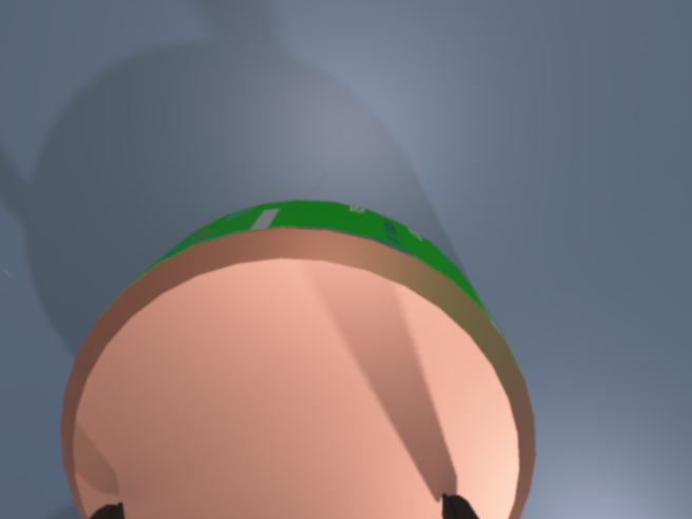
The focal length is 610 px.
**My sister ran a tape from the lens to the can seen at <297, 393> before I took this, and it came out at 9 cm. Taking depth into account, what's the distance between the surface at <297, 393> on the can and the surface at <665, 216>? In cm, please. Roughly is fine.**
around 8 cm

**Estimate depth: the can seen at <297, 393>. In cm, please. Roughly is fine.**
9 cm

